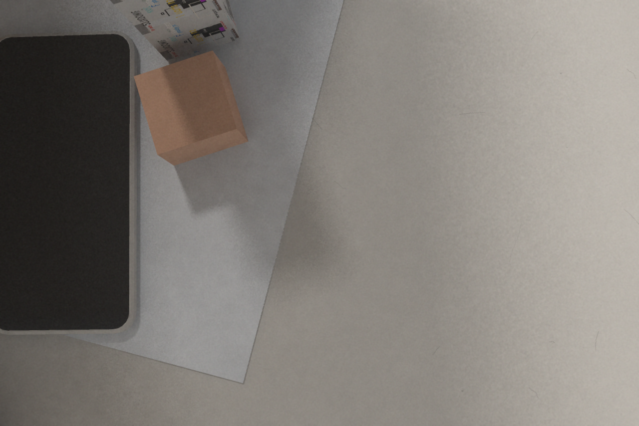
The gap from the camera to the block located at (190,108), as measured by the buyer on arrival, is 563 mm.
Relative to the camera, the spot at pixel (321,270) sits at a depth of 591 mm.
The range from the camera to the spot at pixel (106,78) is 599 mm.
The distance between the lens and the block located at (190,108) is 563 mm.
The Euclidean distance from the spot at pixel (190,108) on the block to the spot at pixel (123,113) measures 49 mm.
